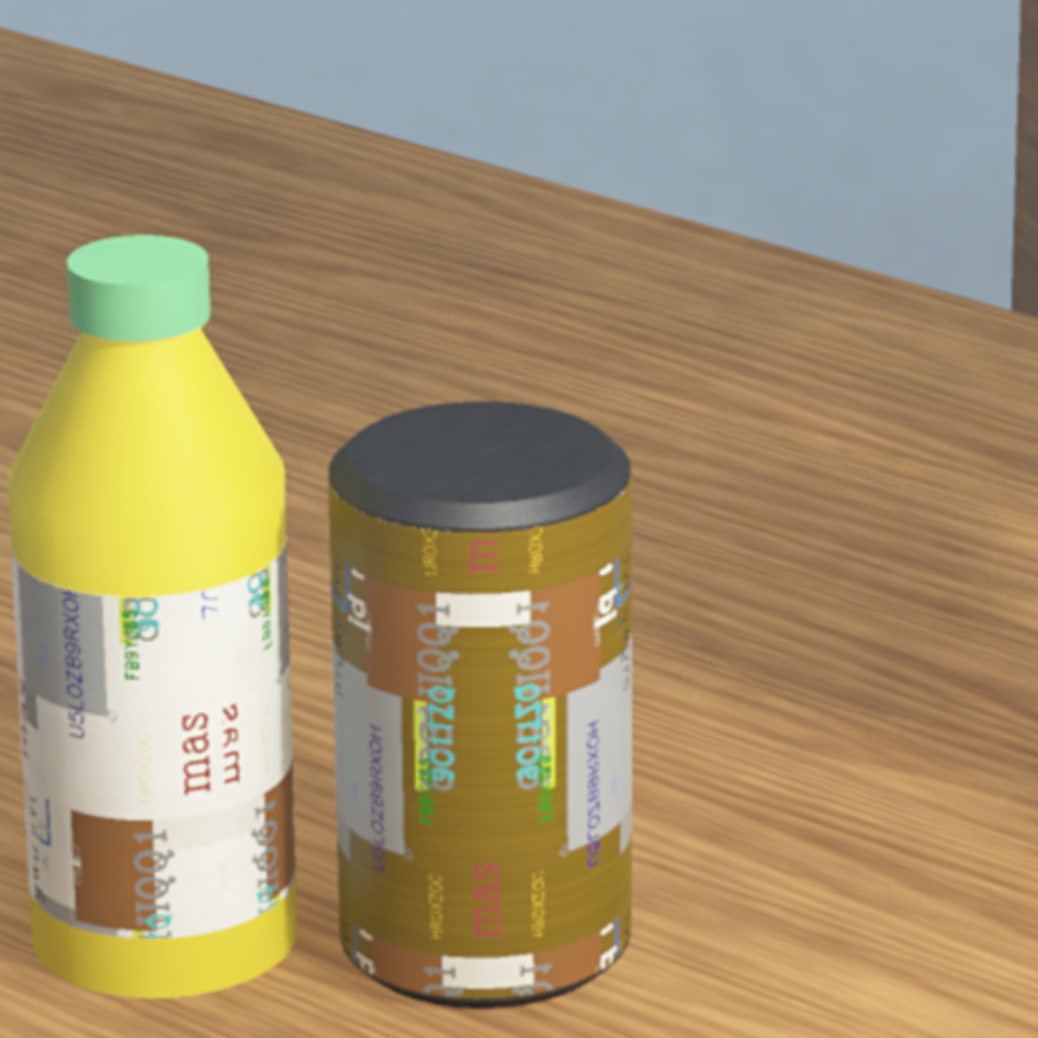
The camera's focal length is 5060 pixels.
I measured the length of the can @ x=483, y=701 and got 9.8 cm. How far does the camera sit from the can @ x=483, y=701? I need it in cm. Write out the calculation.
Actual span: about 9.8 cm (from the question)
Opposite edges: (479, 403), (479, 1008)
Span in the image = 1008 - 403 = 605 px
Depth = focal length * actual span / span in the image = 5060 * 9.8 / 605 = 82.0 cm
